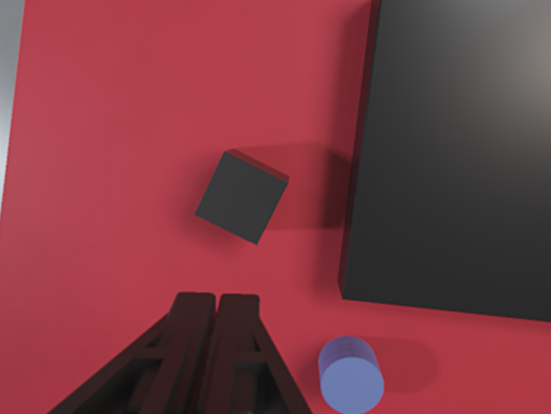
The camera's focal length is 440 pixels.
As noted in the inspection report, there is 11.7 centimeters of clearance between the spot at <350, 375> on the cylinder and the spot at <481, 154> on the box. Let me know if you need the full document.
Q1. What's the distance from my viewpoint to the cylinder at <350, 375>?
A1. 21.3 centimeters.

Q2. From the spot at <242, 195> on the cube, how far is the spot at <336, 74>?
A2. 7.5 centimeters.

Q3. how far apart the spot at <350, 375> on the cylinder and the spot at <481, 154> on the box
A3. 11.7 centimeters.

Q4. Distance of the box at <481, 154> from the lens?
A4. 19 centimeters.

